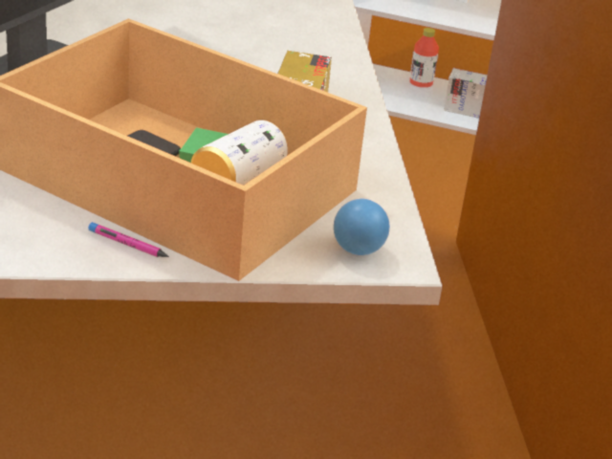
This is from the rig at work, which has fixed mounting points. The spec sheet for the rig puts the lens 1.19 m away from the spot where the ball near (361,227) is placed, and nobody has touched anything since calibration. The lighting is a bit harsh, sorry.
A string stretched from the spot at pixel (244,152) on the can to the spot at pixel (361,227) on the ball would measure 0.15 m.
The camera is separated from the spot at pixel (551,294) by 1.73 m.
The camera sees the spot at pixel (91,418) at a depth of 1.79 m.
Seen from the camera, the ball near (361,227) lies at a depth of 1.19 m.
